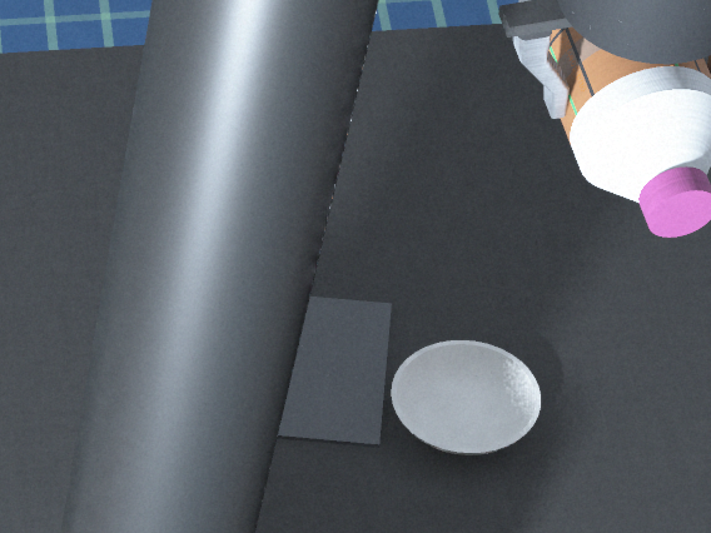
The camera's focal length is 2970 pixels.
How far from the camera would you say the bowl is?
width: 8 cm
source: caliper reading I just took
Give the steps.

Physical span ≈ 8.0 cm, as given
Edges: (392, 397), (540, 397)
Span in pixels = 540 - 392 = 148 px
Depth = focal length · physical span / span in pixels = 2970 · 8.0 / 148 = 160.5 cm
